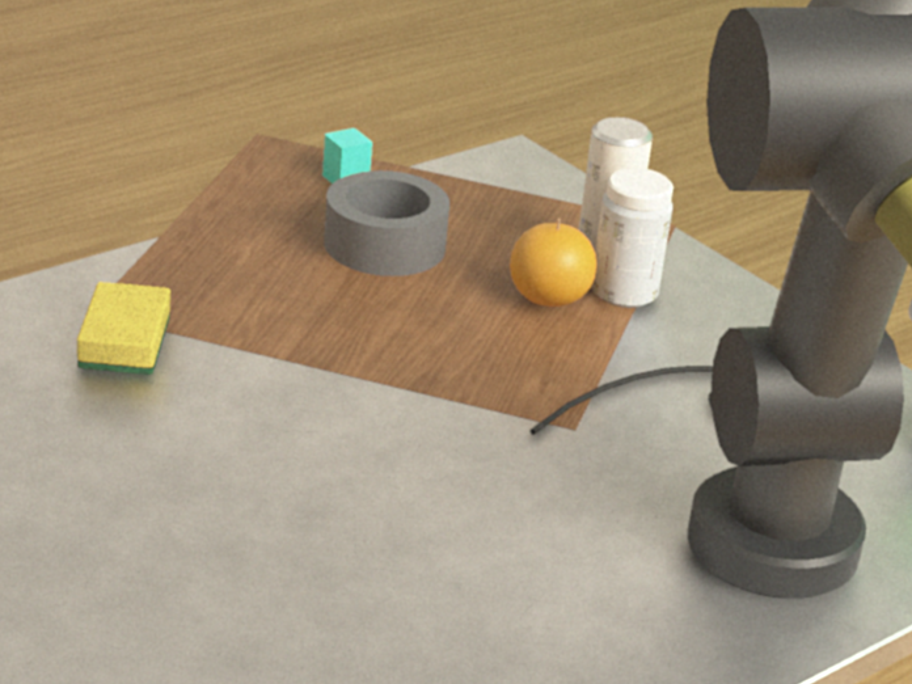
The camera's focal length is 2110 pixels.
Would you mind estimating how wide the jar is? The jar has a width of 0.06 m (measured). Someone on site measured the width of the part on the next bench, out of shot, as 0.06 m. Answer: The width across the jar works out to 0.06 m.
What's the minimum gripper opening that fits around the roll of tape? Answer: For the roll of tape, the width is 0.11 m.
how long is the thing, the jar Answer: The overall length of the jar works out to 0.12 m.
